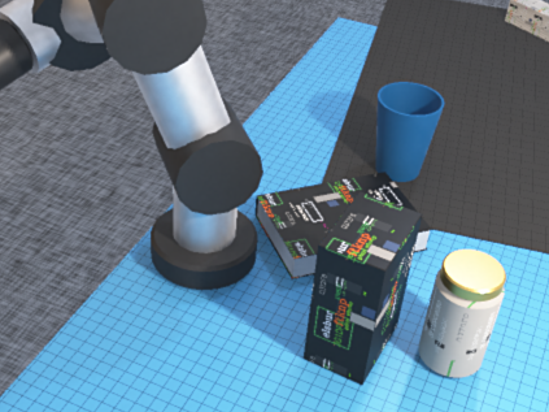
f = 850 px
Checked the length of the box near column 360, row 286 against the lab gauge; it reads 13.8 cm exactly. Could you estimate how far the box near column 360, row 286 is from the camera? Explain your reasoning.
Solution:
Real size ≈ 13.8 cm (from the question)
Edges: (337, 373), (377, 197)
Size in the image = √((377 − 337)² + (373 − 197)²) = 180 px
Depth = focal length × real size / size in the image = 850 × 13.8 / 180 = 65.2 cm
